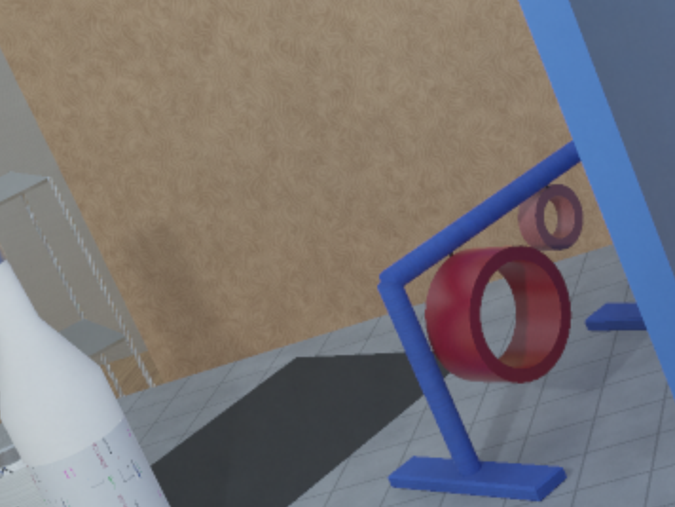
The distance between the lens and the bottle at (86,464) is 1187 mm.
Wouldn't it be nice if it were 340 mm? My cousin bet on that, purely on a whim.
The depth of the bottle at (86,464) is 1187 mm.
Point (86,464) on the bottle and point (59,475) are 20 mm apart.
